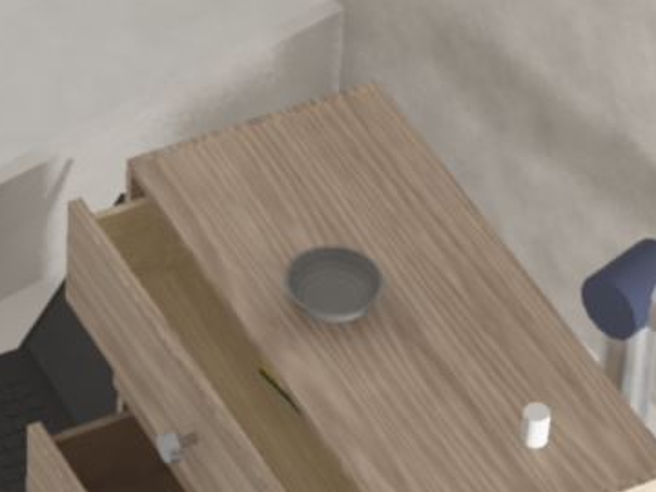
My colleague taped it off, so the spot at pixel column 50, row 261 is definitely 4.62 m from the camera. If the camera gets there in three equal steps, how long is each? Going by the figure you gave, it's 1.54 m.
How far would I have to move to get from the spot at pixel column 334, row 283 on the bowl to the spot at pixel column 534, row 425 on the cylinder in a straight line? I get 0.23 m.
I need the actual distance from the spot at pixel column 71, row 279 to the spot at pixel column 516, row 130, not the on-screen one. I get 0.79 m.
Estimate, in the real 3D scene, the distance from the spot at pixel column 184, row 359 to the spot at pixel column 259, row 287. It comes to 0.09 m.
